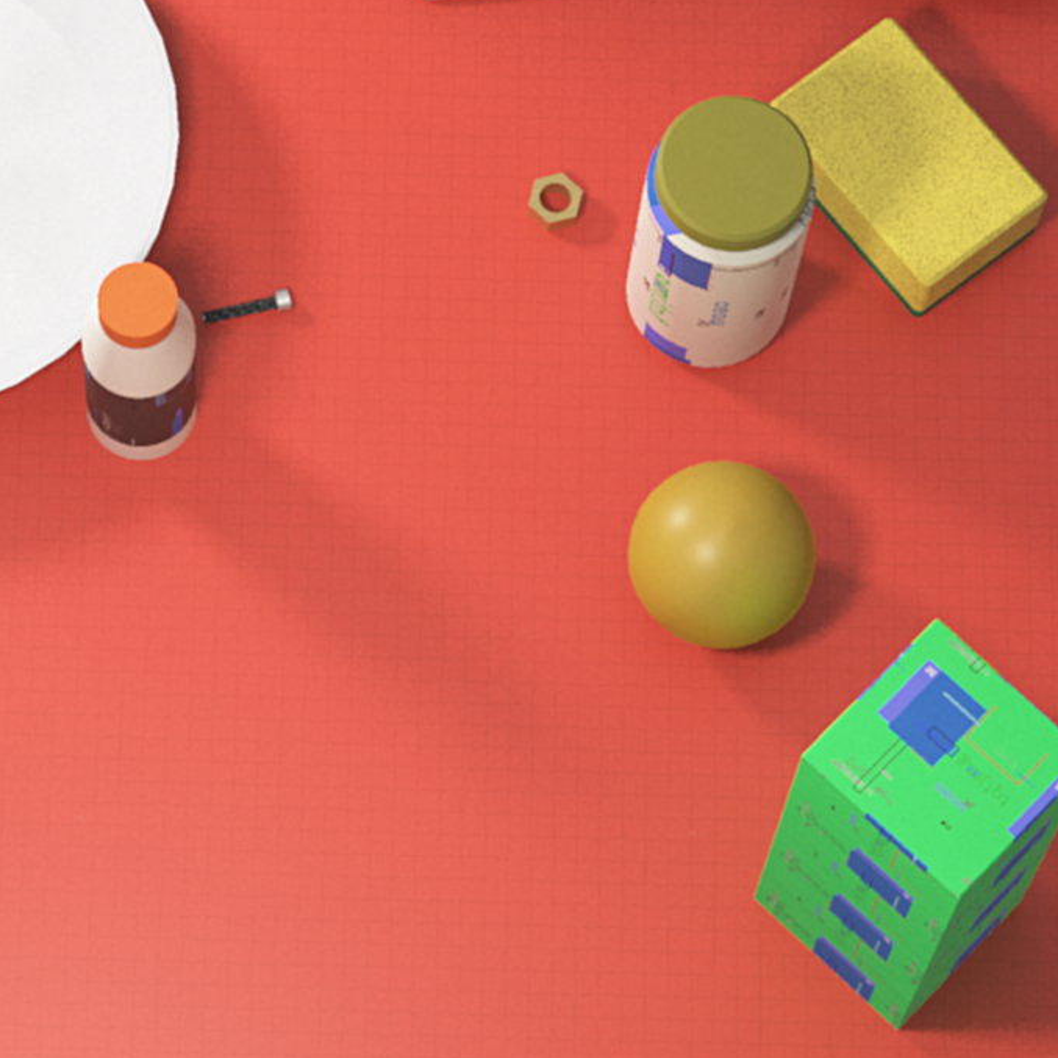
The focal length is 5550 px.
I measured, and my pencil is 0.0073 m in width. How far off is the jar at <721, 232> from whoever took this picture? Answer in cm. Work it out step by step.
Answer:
True size ≈ 6.2 cm
Edge pixels: (641, 210), (800, 252)
Size in pixels = sqrt((800 - 641)^2 + (252 - 210)^2) = 164 px
Depth = focal length * true size / size in pixels = 5550 * 6.2 / 164 = 209.8 cm
